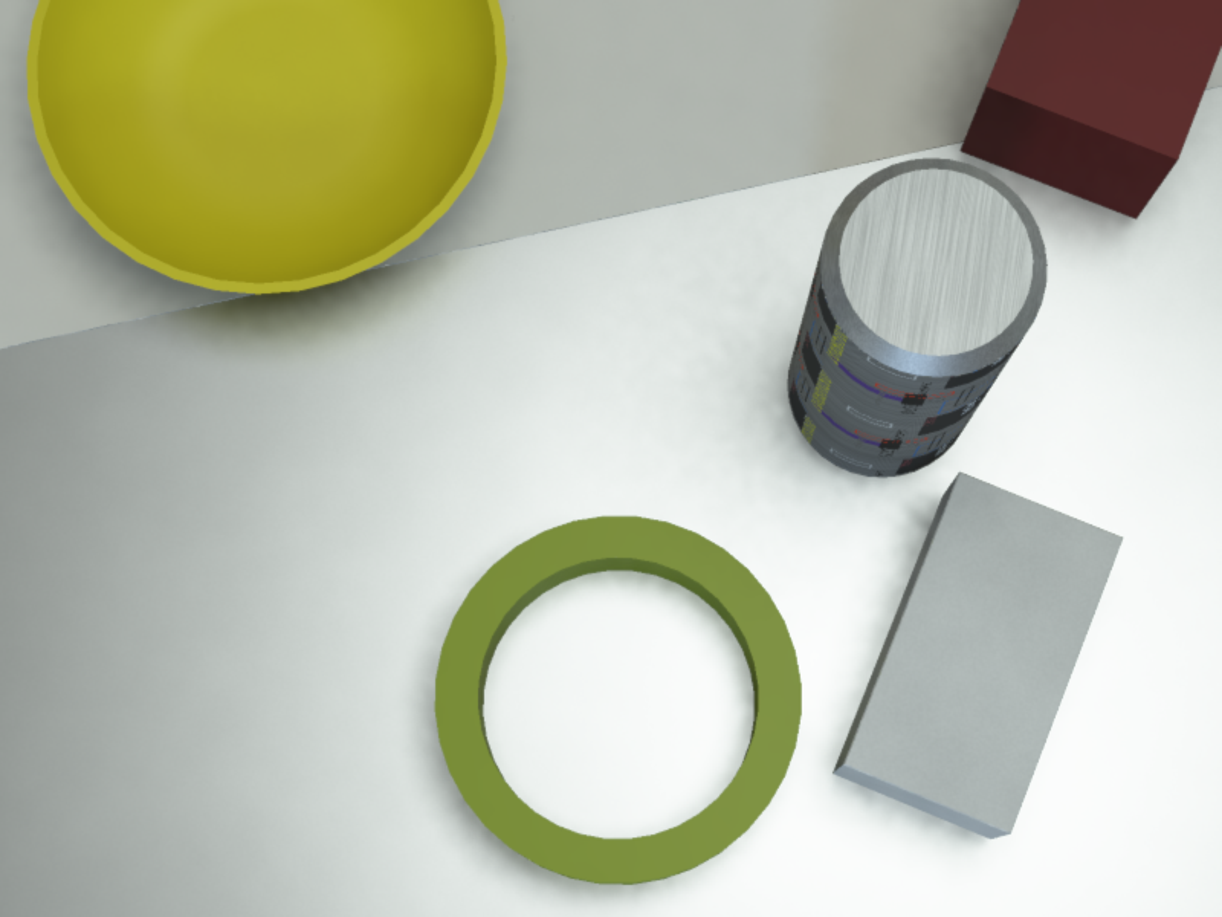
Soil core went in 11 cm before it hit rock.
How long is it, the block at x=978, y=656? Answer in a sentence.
The span of the block at x=978, y=656 along its longest direction is 8.8 cm.
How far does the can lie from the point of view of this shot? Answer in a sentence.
Seen from the camera, the can lies at a depth of 55.4 cm.
